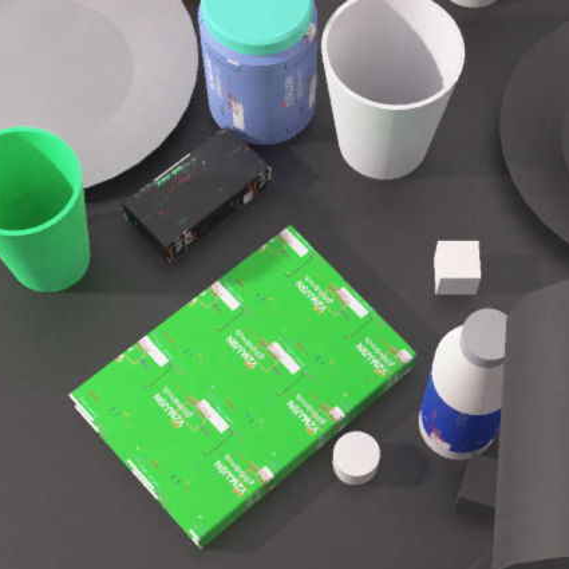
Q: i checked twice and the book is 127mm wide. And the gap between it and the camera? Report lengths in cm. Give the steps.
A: Real size ≈ 12.7 cm (as stated)
Edge pixels: (184, 308), (310, 456)
Size in the image = sqrt((310 - 184)^2 + (456 - 308)^2) = 194 px
Focal length ≈ 1260 px
Distance = focal length * real size / size in the image = 1260 * 12.7 / 194 = 82.5 cm
